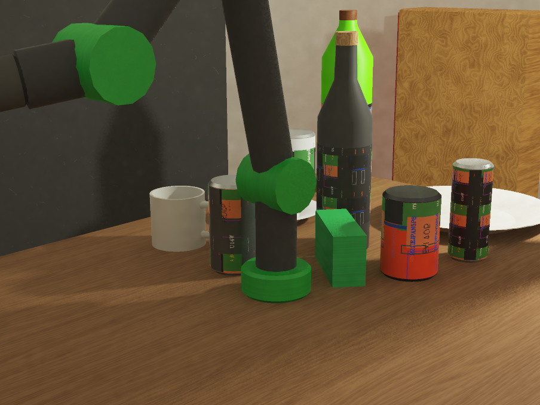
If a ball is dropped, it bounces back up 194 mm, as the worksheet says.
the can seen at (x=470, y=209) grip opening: 52 mm
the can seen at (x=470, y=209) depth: 1156 mm
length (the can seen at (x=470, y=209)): 139 mm
